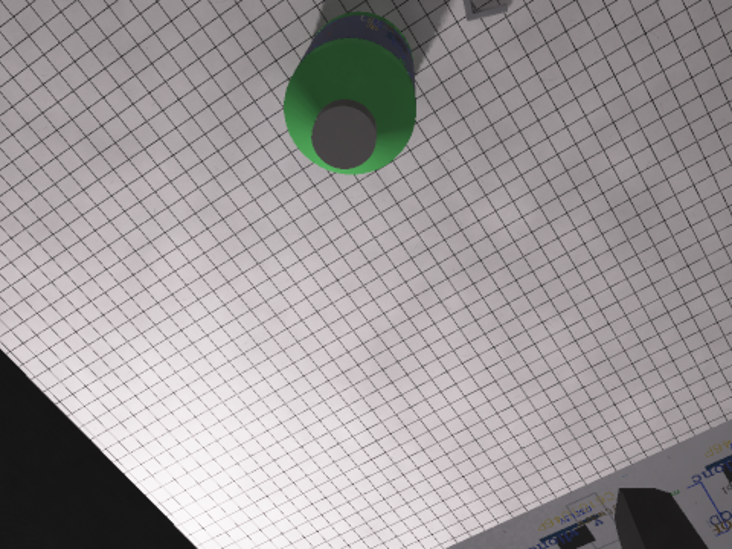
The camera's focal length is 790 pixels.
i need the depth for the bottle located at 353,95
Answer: 376 mm
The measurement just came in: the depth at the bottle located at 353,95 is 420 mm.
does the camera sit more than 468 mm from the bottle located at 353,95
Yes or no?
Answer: No
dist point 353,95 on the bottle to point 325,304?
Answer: 262 mm
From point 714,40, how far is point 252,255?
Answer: 378 mm
